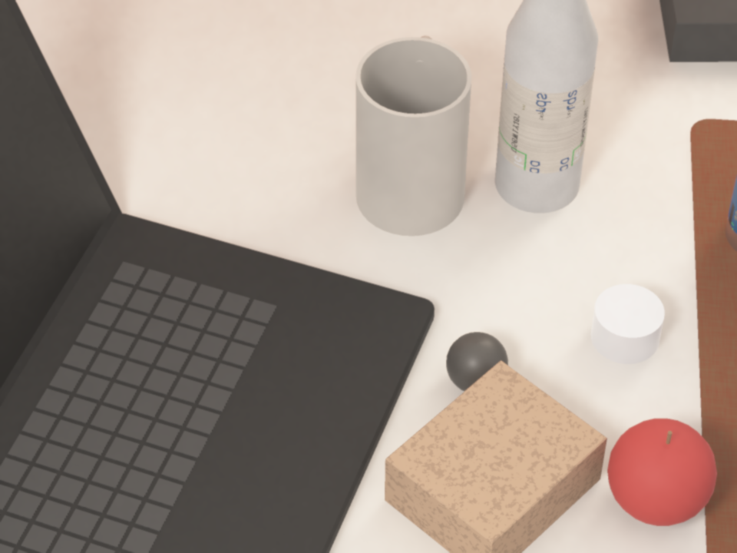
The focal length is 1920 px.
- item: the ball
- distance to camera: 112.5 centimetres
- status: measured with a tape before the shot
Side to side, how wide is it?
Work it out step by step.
Distance = 112.5 cm (as stated)
Edges: (447, 372), (499, 341)
Size in the image = √((499 - 447)² + (372 - 341)²) = 61 px
Actual size = distance × size in the image / focal length = 112.5 × 61 / 1920 = 3.6 cm
